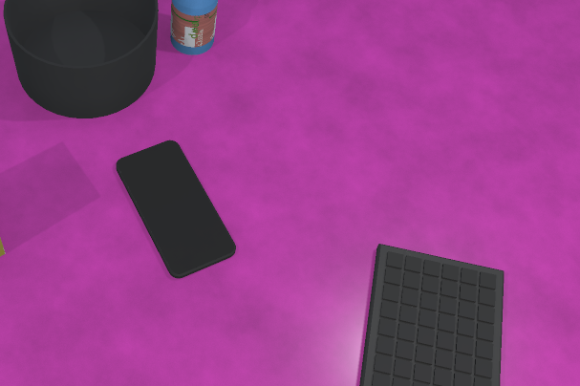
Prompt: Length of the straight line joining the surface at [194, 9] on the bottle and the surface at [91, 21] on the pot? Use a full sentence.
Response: Taking depth into account, the surface at [194, 9] on the bottle and the surface at [91, 21] on the pot are 152mm apart.

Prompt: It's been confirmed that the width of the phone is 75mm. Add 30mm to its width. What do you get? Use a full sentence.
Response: It works out to 105mm.

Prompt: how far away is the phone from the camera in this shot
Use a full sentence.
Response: The phone is at a depth of 916mm.

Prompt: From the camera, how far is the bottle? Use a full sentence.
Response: The camera is separated from the bottle by 969mm.

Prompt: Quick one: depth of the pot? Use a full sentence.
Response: The camera depth at the pot is 1056mm.

